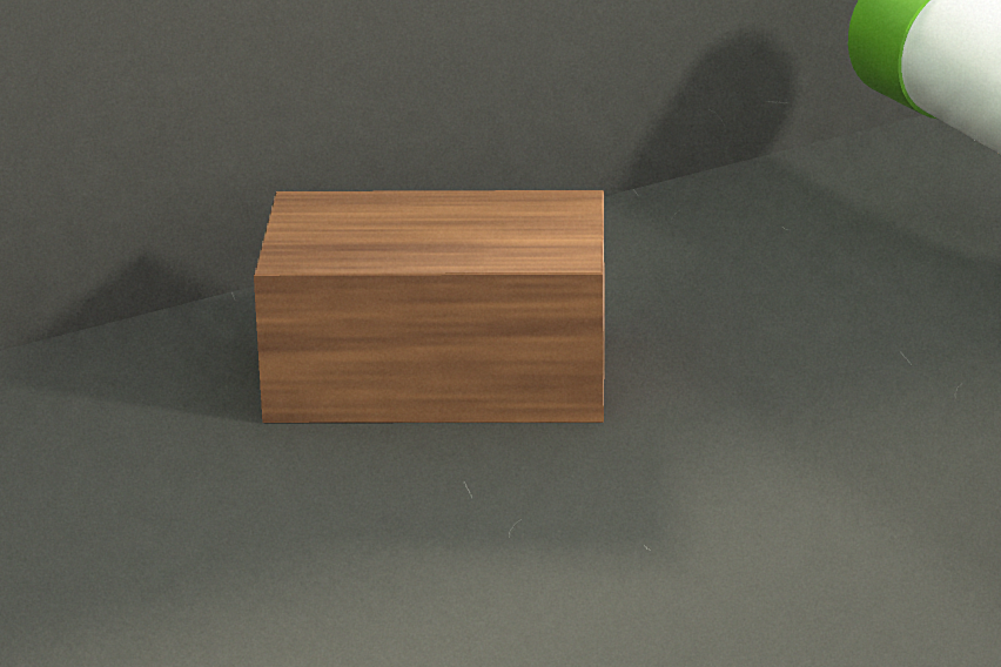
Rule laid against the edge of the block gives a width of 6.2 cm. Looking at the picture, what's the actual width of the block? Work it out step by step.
Physical size ≈ 6.2 cm (as stated)
There's nothing to calculate: the width is 6.2 cm.
